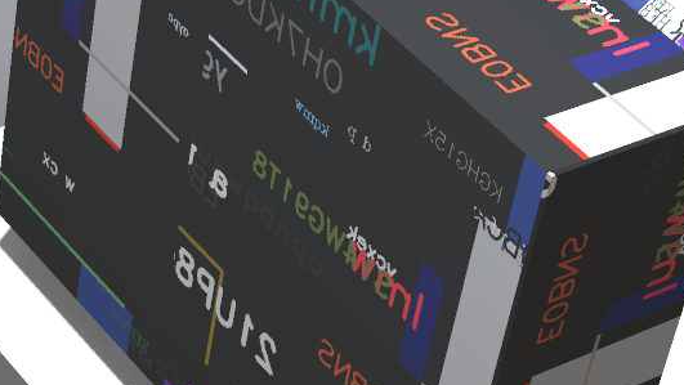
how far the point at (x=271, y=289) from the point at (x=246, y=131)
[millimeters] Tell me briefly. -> roughly 41 millimetres
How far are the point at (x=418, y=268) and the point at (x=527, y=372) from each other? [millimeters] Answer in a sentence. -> My estimate is 34 millimetres.
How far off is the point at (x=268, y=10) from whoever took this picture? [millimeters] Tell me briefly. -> Around 613 millimetres.
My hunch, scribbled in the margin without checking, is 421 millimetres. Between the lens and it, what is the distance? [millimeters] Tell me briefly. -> 613 millimetres.
